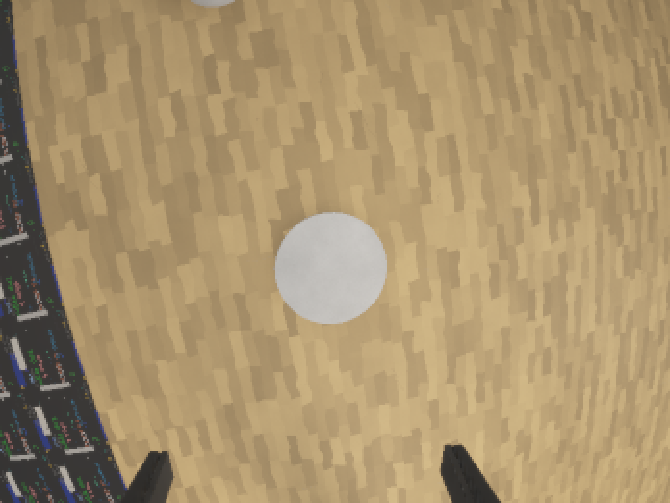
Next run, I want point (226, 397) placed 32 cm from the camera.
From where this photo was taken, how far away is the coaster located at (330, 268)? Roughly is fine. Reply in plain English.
Around 38 cm.
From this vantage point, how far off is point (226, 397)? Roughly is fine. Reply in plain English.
About 38 cm from the camera.
